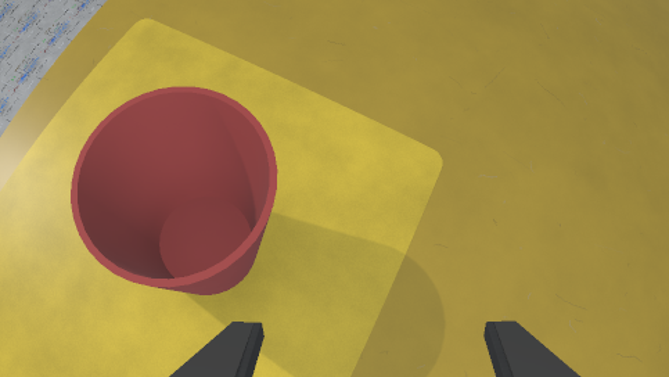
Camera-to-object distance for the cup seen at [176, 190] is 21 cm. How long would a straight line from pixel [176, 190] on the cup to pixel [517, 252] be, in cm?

Straight line: 18 cm.

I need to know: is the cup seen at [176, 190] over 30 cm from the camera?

no

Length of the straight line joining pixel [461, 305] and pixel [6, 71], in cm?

Straight line: 157 cm.

